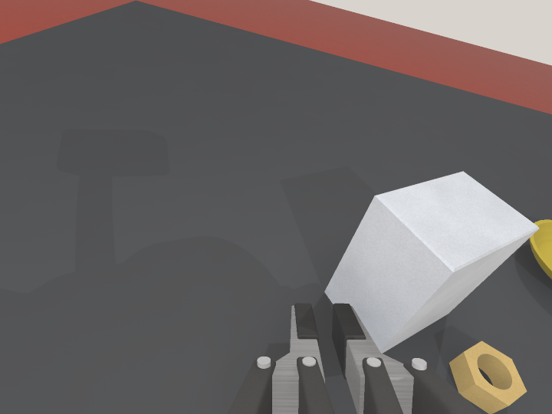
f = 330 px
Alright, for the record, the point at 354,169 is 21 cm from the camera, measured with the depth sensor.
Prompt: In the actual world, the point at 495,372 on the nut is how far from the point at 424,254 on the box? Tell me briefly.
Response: Straight line: 7 cm.

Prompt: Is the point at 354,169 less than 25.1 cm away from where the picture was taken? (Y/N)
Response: Y.

